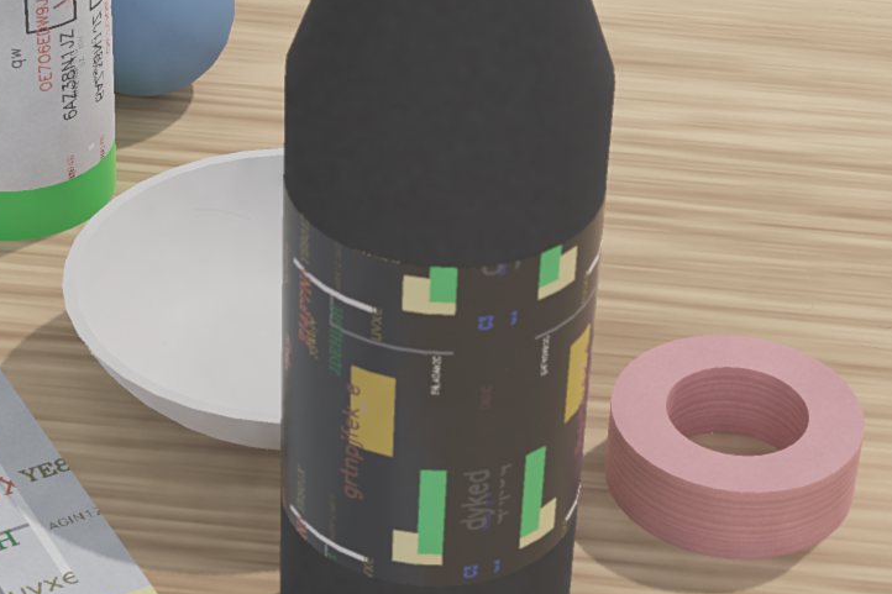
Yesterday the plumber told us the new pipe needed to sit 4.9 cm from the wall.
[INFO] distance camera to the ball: 71 cm
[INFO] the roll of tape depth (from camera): 58 cm
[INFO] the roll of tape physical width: 6 cm
